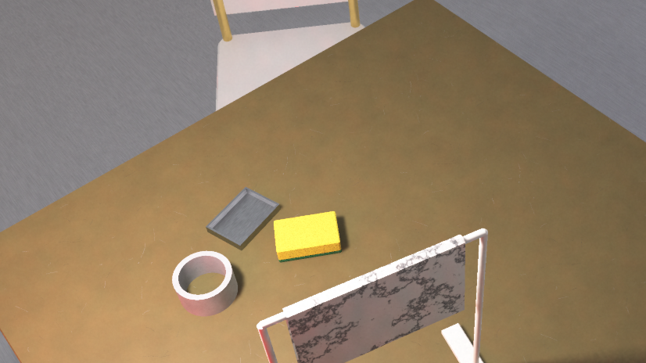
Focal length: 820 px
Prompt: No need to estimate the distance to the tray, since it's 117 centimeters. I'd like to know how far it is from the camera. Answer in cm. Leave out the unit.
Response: 117

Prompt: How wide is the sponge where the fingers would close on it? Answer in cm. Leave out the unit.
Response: 6

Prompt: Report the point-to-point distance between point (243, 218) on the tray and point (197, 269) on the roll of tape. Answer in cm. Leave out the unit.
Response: 11

